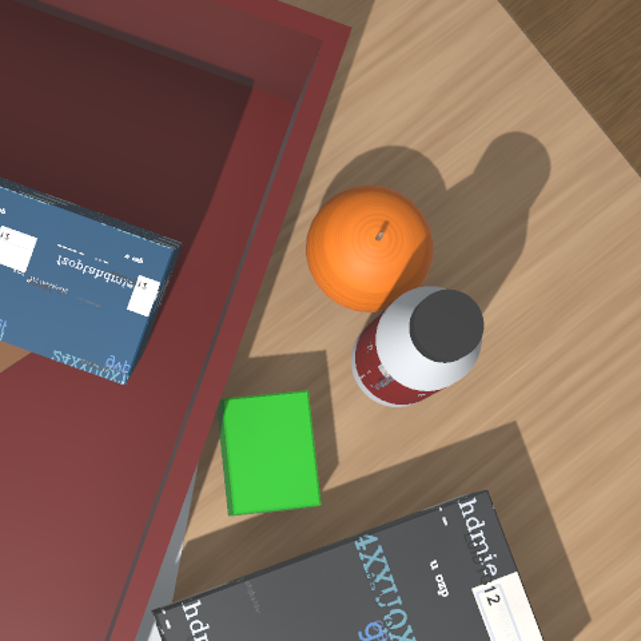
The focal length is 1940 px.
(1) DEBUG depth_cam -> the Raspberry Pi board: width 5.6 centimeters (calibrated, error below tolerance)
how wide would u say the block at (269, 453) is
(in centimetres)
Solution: 4.4 centimeters
